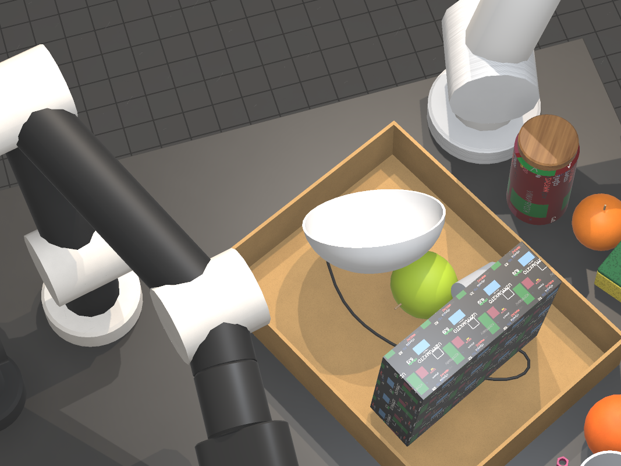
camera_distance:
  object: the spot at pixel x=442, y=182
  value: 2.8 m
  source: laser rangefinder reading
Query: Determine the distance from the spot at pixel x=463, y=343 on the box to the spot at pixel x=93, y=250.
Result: about 0.53 m
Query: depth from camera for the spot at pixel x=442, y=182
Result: 2.8 m
